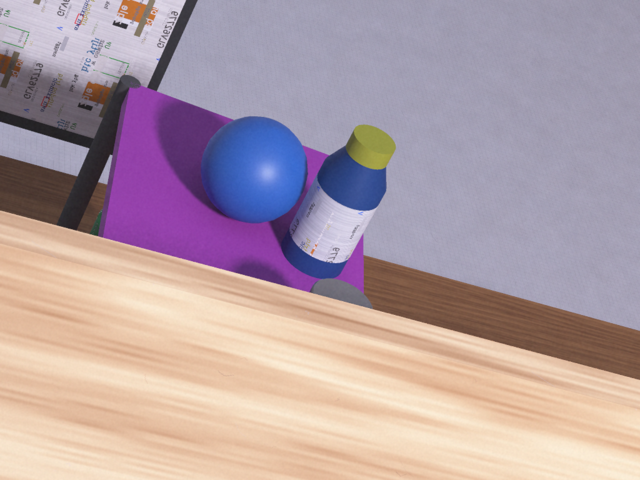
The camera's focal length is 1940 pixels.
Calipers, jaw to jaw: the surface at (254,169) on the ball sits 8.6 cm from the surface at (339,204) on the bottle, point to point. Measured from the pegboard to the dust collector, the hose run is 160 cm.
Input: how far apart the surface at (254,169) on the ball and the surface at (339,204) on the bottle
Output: 8.6 cm
